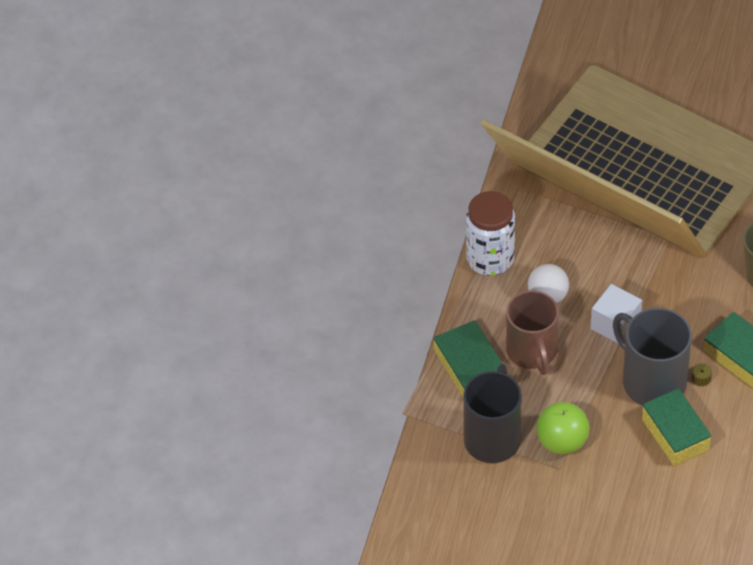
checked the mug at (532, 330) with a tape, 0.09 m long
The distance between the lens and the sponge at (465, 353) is 3.48 m.
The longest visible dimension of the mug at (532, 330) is 0.09 m.
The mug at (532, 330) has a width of 0.06 m.
